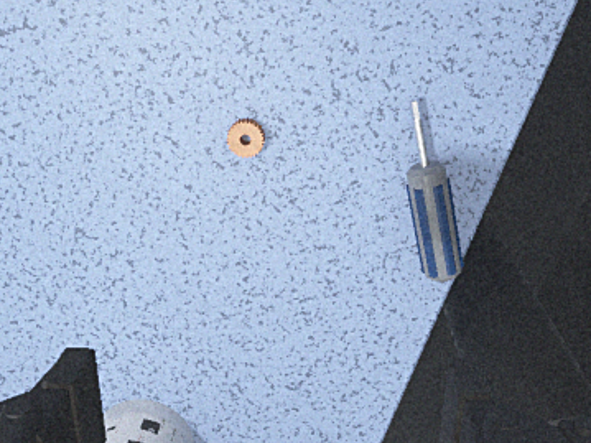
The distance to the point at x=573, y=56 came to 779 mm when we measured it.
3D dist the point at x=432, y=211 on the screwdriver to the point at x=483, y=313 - 190 mm
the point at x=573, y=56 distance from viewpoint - 779 mm
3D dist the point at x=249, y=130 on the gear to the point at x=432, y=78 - 82 mm
